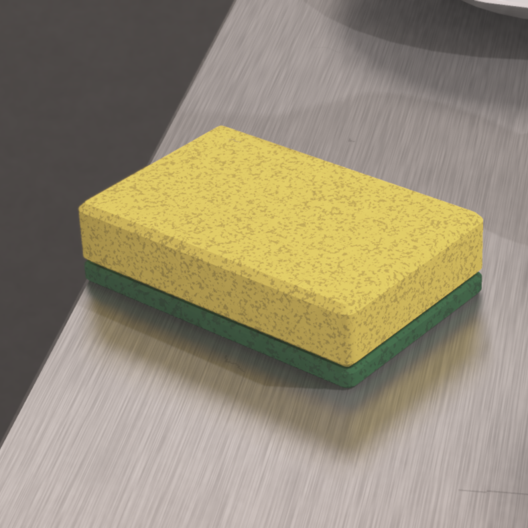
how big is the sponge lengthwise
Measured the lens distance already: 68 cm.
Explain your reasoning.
Depth = 68.0 cm (given)
Edge pixels: (100, 193), (450, 313)
Size in the image = √((450 − 100)² + (313 − 193)²) = 370 px
Focal length ≈ 1940 px
Actual size = depth × size in the image ÷ focal length = 68.0 × 370 ÷ 1940 = 13.0 cm
